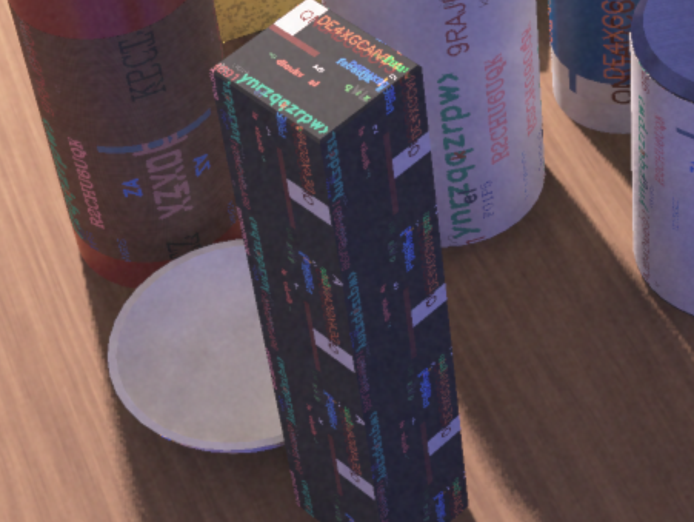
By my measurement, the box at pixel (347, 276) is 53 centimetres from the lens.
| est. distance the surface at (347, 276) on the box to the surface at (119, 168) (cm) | 15 |
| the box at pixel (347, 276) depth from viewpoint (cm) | 53 |
